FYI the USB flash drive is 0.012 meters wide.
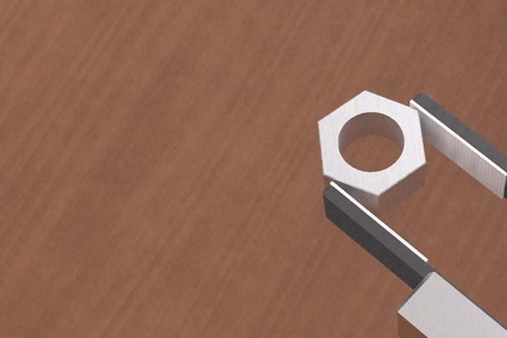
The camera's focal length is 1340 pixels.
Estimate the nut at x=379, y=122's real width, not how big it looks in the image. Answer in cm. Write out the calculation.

Distance ≈ 33.3 cm
Edges: (321, 160), (423, 146)
Span in the image = √((423 − 321)² + (160 − 146)²) = 103 px
True span = distance × span in the image / focal length = 33.3 × 103 / 1340 = 2.6 cm
